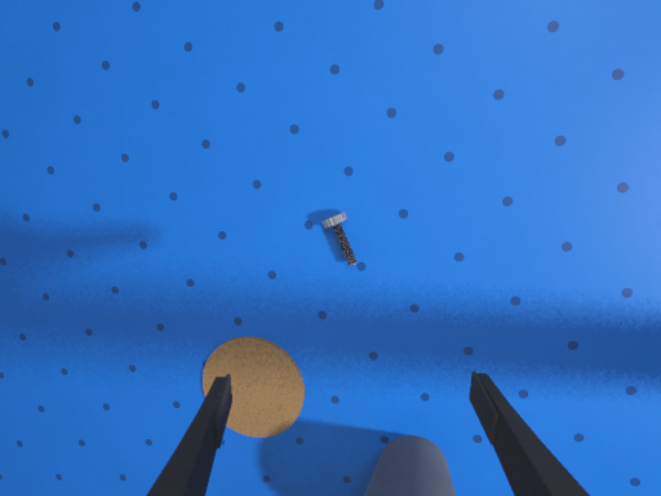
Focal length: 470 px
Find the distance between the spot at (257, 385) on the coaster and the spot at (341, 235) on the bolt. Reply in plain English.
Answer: They're about 6 inches apart.
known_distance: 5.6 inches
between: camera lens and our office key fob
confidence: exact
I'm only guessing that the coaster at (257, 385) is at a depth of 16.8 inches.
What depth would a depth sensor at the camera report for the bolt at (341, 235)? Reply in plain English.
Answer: Somewhere near 13.8 inches.
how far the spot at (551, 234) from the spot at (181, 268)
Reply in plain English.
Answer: About 11.5 inches apart.
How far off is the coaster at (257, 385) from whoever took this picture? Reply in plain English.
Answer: 15.7 inches.
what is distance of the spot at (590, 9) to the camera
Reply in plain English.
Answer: That's 11.9 inches.
